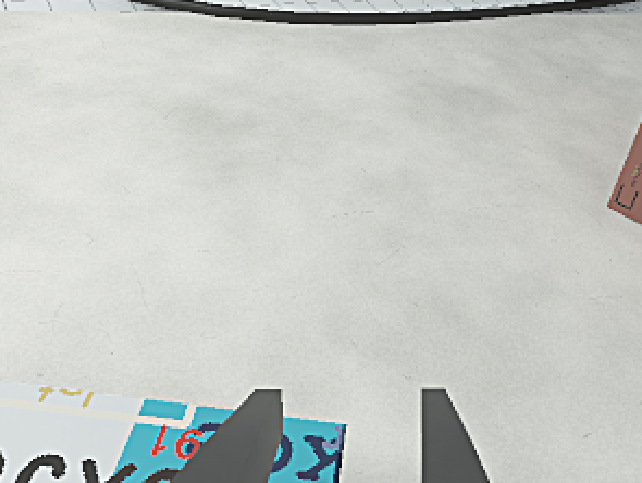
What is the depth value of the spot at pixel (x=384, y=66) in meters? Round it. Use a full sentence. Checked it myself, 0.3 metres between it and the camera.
The scene depth at the spot at pixel (x=384, y=66) is 0.3 metres.

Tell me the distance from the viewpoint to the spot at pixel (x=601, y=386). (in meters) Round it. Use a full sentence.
Relative to the camera, the spot at pixel (x=601, y=386) sits at a depth of 0.17 metres.

